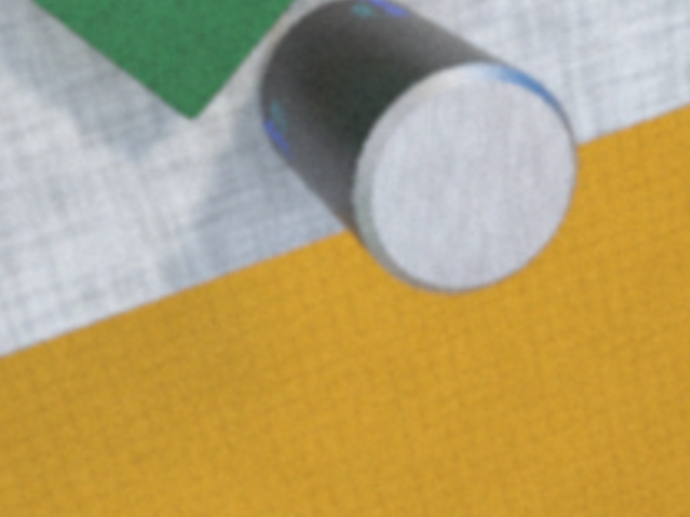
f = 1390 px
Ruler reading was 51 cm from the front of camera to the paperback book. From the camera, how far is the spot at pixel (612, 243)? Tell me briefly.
The depth of the spot at pixel (612, 243) is 150.8 cm.
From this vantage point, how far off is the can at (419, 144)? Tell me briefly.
Relative to the camera, the can at (419, 144) sits at a depth of 40.9 cm.
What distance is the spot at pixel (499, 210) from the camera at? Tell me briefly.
The distance from the camera to the spot at pixel (499, 210) is 42.6 cm.
